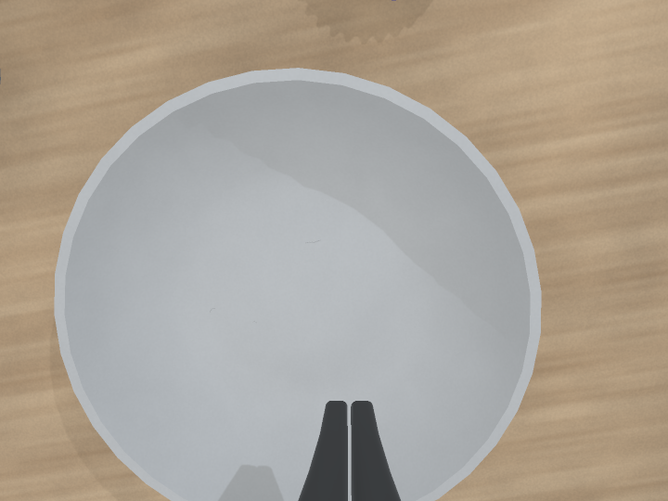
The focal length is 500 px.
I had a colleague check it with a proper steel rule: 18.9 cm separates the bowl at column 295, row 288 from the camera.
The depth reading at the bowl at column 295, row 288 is 18.9 cm.
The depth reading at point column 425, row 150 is 15.8 cm.
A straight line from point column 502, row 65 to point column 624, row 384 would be 13.1 cm long.
